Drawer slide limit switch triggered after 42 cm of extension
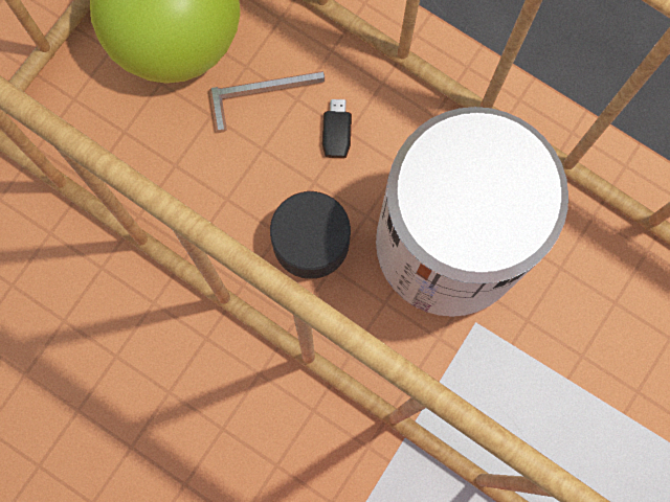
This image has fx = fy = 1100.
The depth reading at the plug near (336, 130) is 55.4 cm.
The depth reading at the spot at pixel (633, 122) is 123.6 cm.
